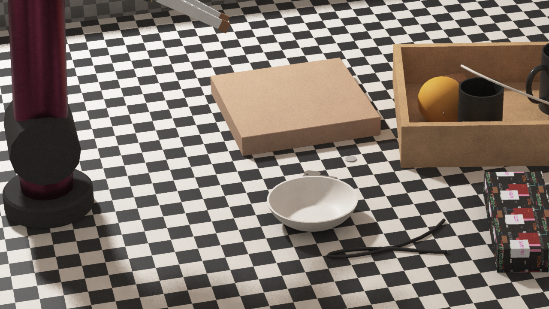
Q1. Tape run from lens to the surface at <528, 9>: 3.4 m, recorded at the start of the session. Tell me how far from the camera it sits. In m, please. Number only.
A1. 3.4

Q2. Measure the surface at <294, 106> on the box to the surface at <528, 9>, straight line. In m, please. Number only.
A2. 0.7

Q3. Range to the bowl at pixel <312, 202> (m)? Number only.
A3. 2.72

